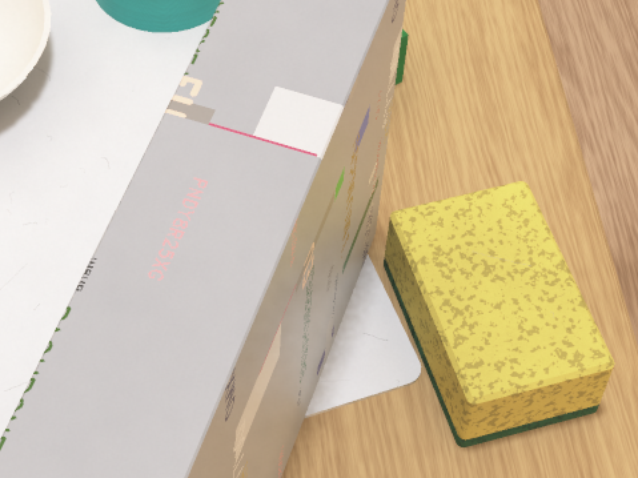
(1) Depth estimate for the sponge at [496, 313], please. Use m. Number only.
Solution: 0.692
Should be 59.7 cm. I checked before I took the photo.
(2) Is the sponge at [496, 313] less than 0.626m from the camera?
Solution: Yes
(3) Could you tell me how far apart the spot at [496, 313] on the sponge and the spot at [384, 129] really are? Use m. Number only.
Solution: 0.077
